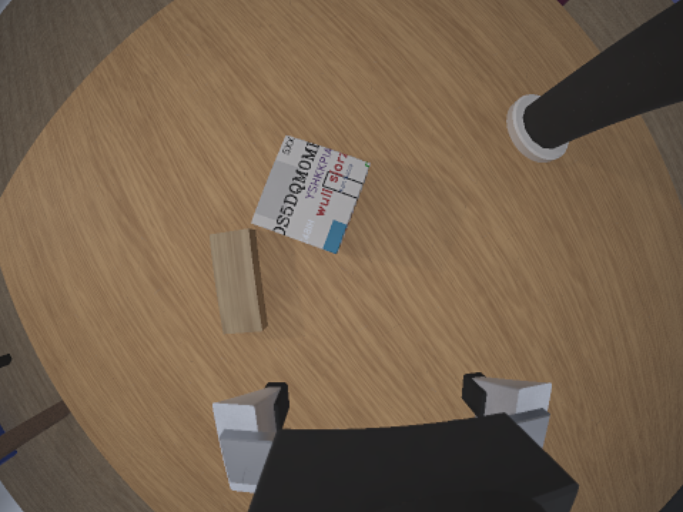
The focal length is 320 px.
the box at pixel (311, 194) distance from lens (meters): 0.283
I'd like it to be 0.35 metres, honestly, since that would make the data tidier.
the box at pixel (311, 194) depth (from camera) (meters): 0.283
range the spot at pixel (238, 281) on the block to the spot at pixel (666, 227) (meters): 0.662
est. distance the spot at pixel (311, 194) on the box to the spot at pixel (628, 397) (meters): 0.59
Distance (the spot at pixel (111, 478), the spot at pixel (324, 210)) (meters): 2.345
